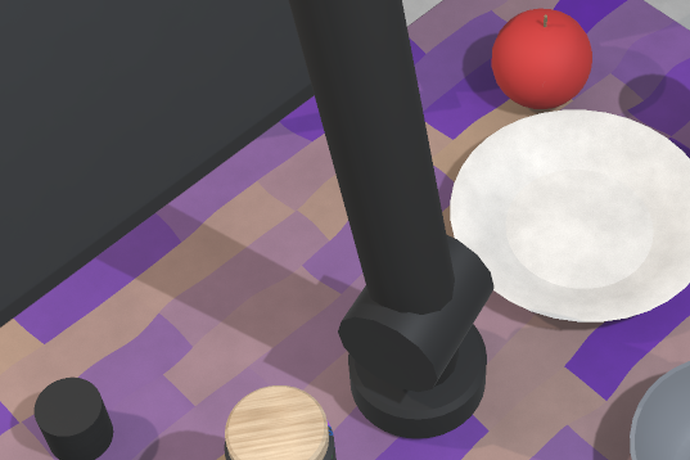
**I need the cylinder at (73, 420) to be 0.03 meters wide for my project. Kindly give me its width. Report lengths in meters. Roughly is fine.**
about 0.04 meters

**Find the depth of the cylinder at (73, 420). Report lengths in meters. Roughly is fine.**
about 0.89 meters

